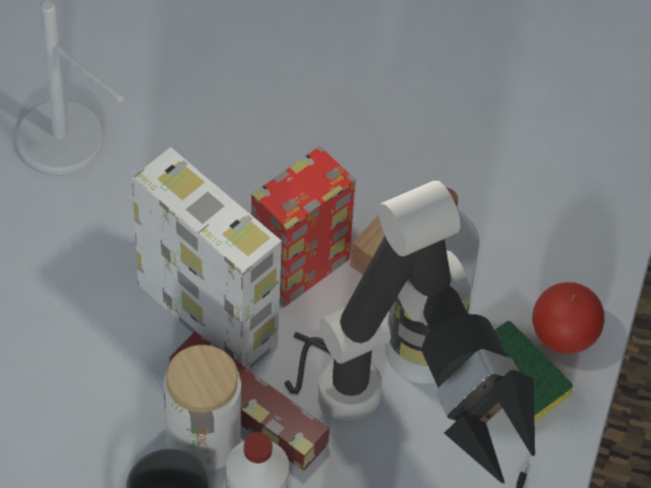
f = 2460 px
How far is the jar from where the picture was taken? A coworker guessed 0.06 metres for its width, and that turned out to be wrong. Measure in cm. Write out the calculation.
Physical span ≈ 8.1 cm
Edge pixels: (165, 408), (240, 408)
Apparent span = 240 − 165 = 75 px
Distance = focal length × physical span ÷ apparent span = 2460 × 8.1 ÷ 75 = 265.7 cm
